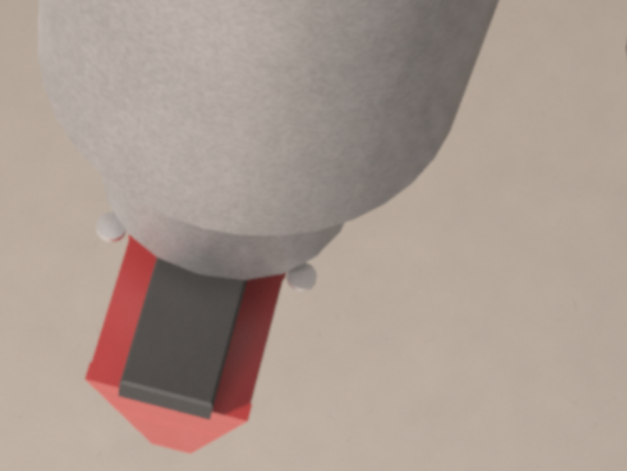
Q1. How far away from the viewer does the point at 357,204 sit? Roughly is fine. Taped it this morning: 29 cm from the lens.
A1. 29 cm

